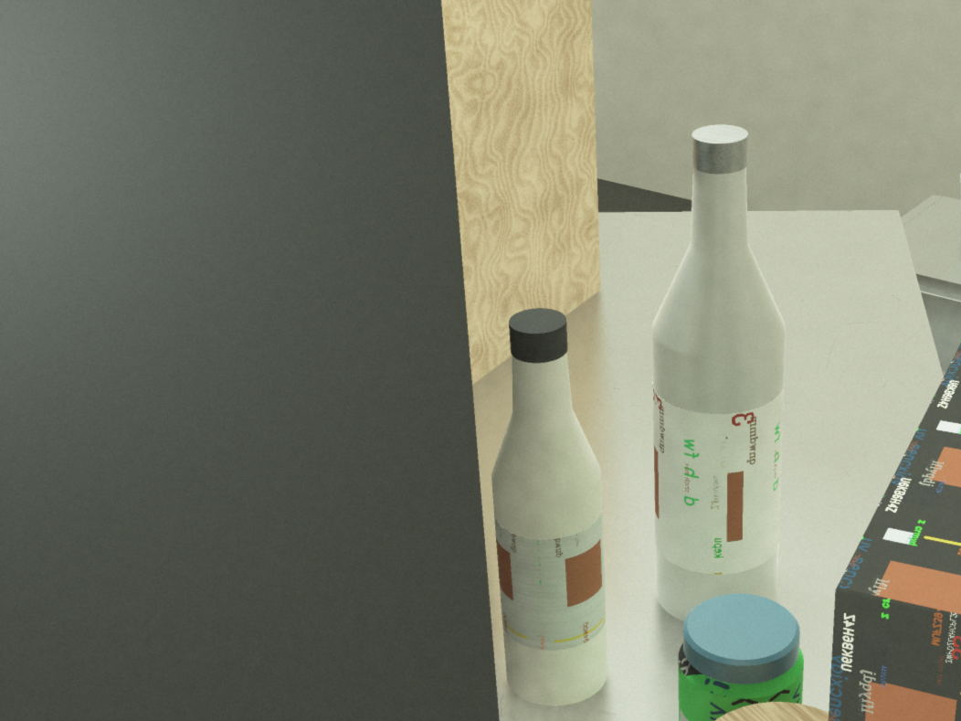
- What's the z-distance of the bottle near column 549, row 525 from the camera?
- 32.5 inches
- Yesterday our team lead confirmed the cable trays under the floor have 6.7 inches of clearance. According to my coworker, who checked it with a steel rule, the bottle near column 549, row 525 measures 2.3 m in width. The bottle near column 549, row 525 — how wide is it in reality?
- About 2.3 inches, going by the photo. Is 2.3 m a typo?
